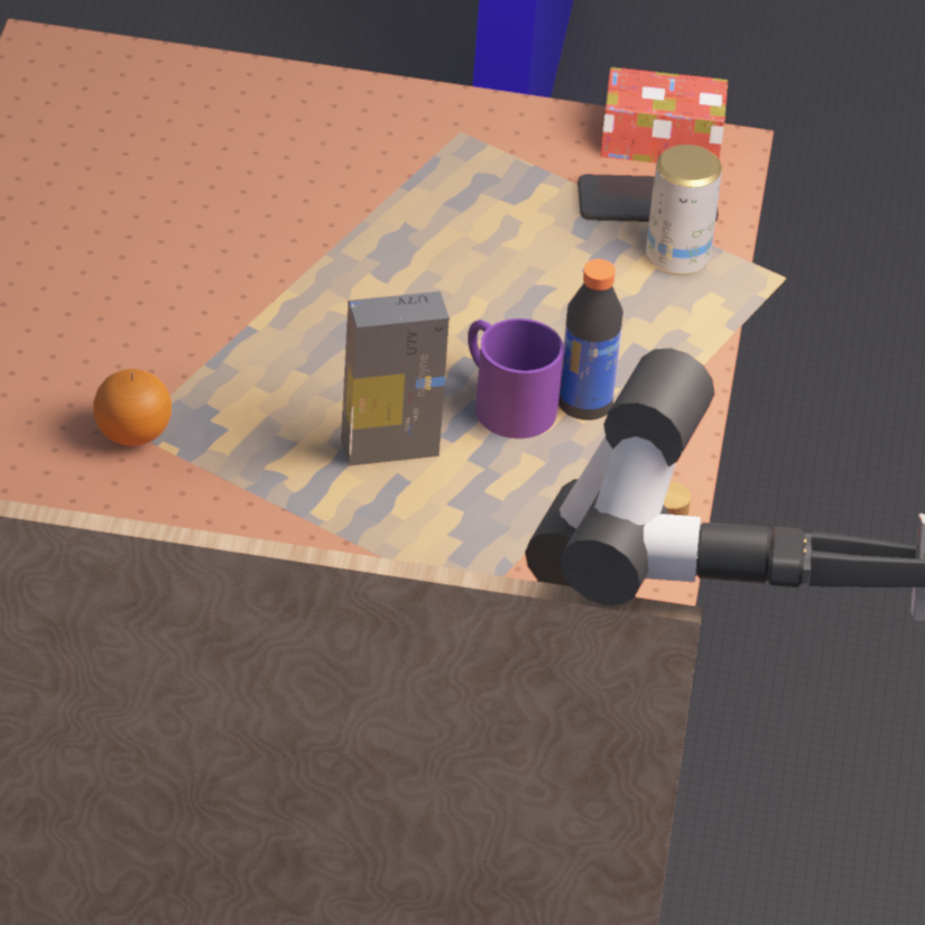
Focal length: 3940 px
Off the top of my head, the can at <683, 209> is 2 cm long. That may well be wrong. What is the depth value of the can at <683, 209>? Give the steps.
Actual size ≈ 13.3 cm
Opposite edges: (674, 274), (692, 145)
Size in pixels = √((692 - 674)² + (274 - 145)²) = 130 px
Depth = focal length × actual size / size in pixels = 3940 × 13.3 / 130 = 403.1 cm
